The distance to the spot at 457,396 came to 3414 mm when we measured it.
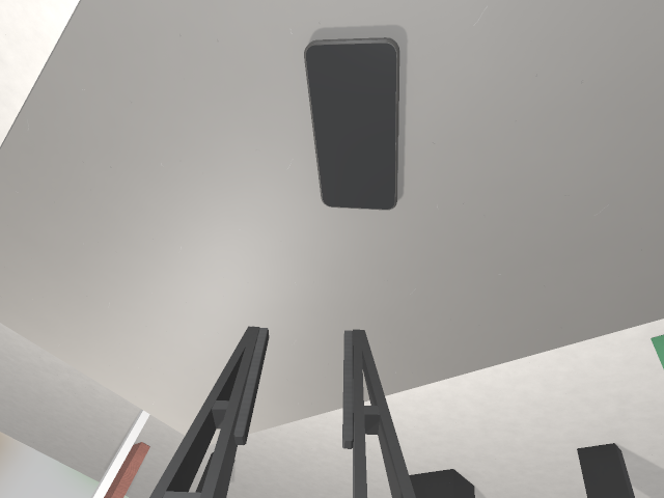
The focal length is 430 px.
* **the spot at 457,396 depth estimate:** 3414 mm
